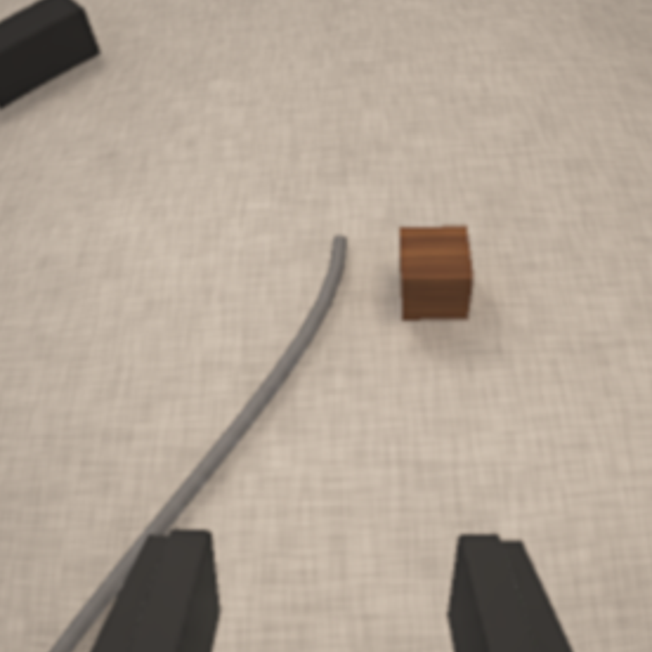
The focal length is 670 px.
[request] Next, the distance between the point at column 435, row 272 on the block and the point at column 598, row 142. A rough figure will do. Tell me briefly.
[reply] Just about 13 centimeters.
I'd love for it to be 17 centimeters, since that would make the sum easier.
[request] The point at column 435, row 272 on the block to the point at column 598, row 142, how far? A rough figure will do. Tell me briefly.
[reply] 13 centimeters
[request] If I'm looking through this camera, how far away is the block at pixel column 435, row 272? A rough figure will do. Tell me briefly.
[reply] I'd say 21 centimeters.
